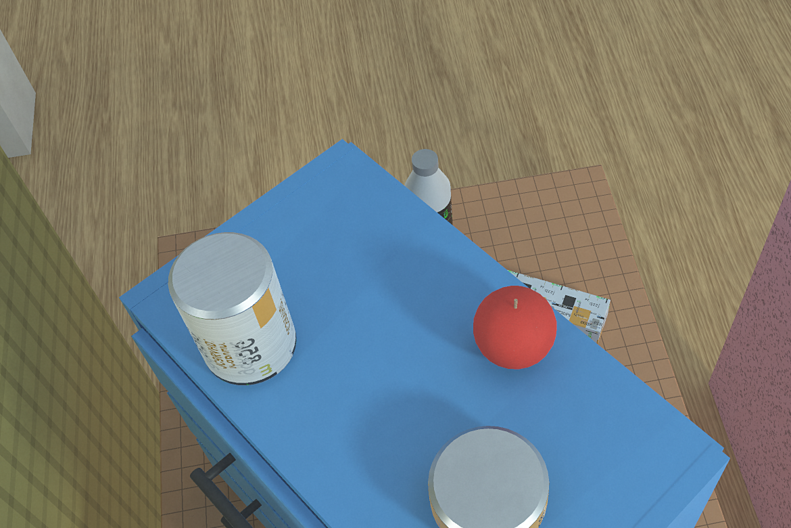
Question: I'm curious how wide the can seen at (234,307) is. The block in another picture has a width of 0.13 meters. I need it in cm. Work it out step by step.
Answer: Depth ≈ 69.3 cm
Edge pixels: (189, 331), (280, 286)
Span in the image = √((280 − 189)² + (331 − 286)²) = 102 px
Focal length ≈ 970 px
Actual span = depth × span in the image ÷ focal length = 69.3 × 102 ÷ 970 = 7.3 cm
